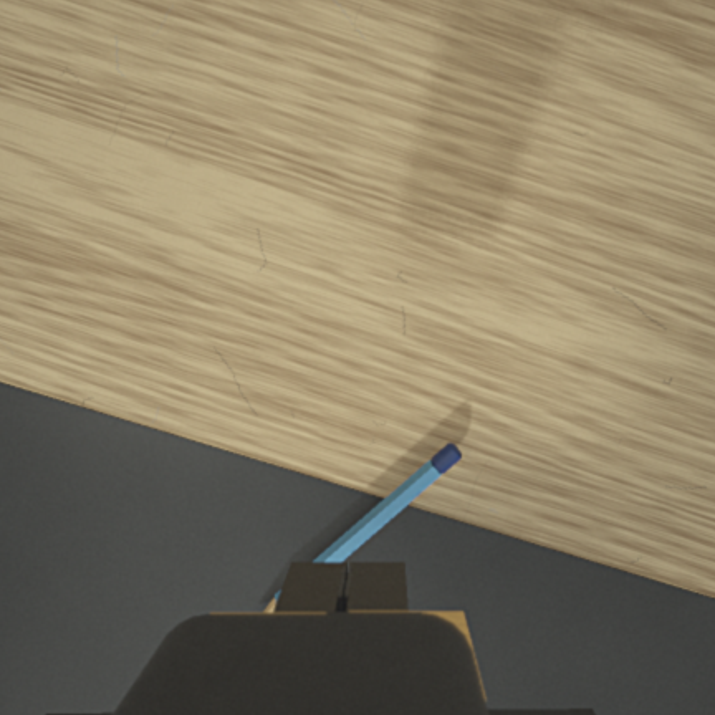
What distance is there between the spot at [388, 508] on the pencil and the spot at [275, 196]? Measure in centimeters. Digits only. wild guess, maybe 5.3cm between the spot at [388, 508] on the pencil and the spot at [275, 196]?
11.3

